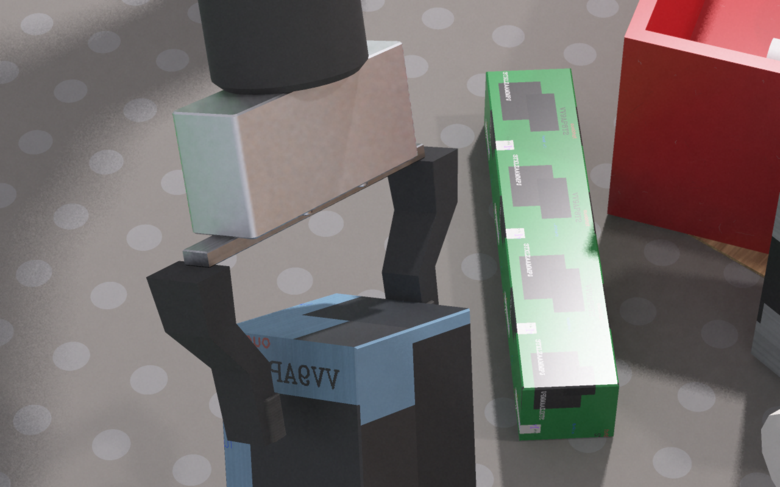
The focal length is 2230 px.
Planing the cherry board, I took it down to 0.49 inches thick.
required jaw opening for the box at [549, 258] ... 1.9 inches
